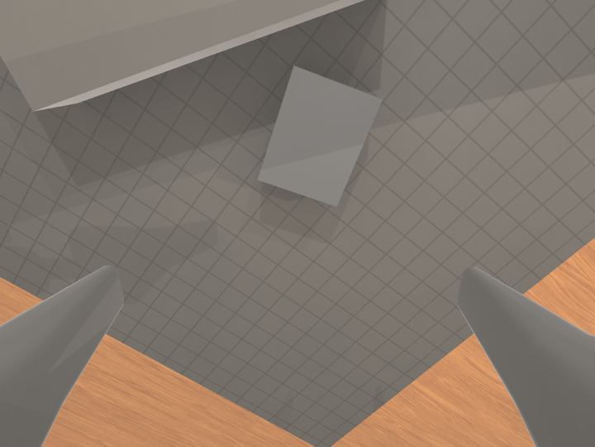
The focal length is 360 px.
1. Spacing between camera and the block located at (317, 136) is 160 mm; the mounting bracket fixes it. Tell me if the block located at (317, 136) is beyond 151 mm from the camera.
Yes
